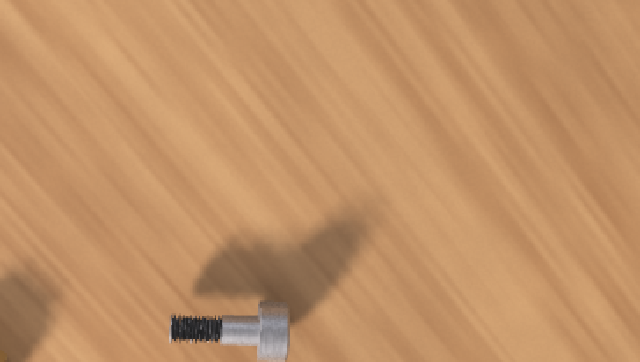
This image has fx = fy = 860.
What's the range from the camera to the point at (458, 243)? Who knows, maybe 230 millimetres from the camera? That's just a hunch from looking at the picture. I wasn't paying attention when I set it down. roughly 228 millimetres
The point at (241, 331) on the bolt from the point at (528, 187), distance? roughly 83 millimetres
